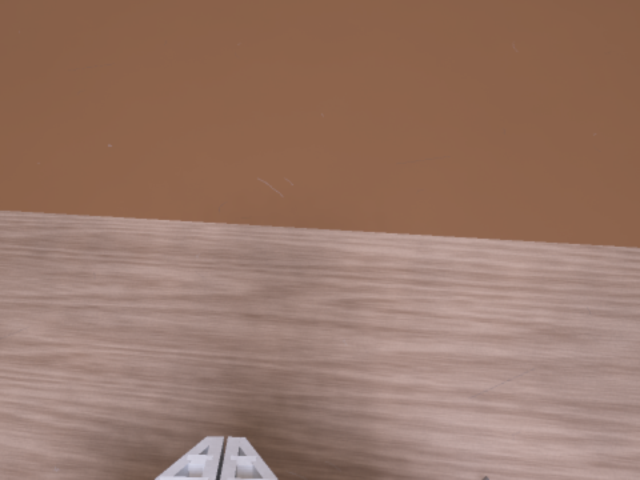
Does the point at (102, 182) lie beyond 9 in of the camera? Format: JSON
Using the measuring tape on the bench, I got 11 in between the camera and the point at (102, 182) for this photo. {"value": true}
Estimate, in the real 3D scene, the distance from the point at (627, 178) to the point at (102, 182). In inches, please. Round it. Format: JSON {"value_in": 10}
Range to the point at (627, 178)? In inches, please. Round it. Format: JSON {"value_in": 11}
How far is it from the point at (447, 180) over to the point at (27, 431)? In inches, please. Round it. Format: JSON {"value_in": 8}
